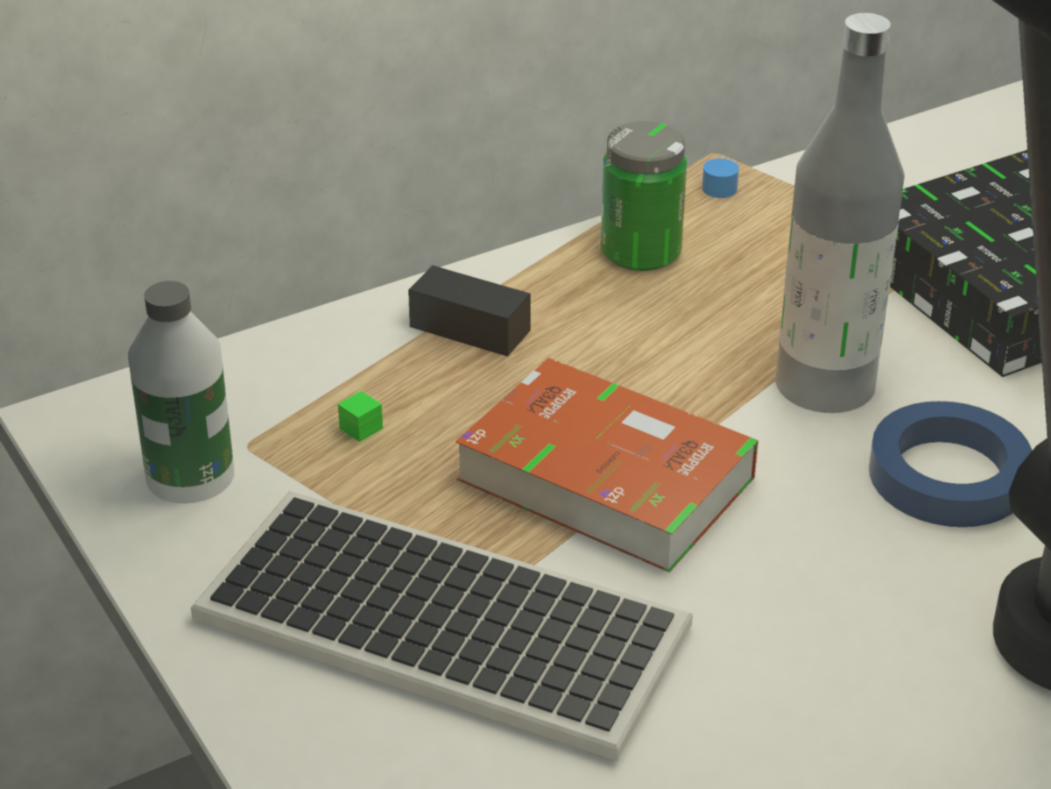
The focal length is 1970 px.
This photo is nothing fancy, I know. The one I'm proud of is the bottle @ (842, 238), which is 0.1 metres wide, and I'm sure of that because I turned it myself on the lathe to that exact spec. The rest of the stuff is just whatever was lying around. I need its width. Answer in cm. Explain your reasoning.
Real size = 10.0 cm (your figure)
No estimate is needed, so the answer is 10.0 cm.
